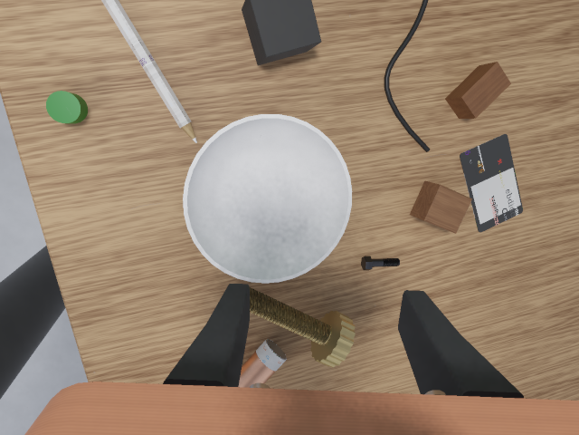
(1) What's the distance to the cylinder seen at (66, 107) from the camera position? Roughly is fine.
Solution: approx. 28cm
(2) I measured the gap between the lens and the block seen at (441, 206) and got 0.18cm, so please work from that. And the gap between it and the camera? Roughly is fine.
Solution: That 0.18cm doesn't fit this picture. I'd estimate 36cm.
